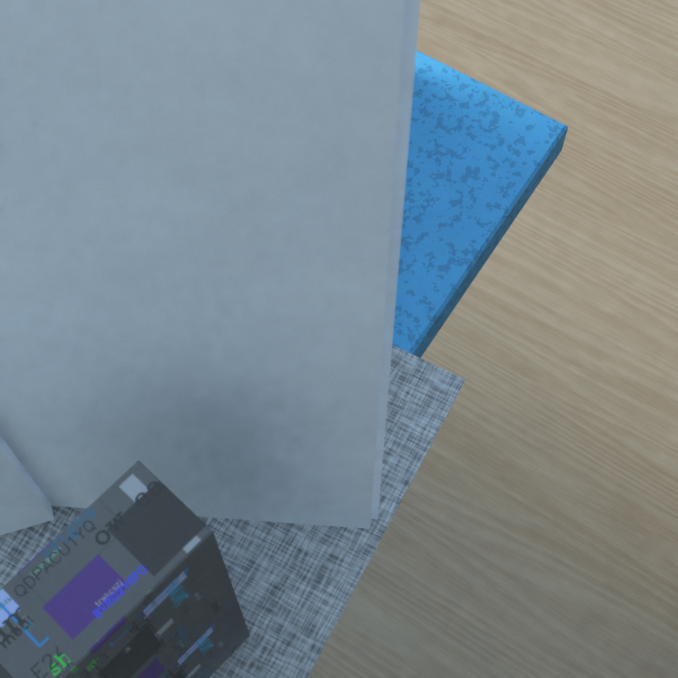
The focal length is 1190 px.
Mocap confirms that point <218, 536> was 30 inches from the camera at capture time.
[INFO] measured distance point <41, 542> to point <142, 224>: 15 inches
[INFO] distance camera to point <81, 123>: 15 inches
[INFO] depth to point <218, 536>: 30 inches
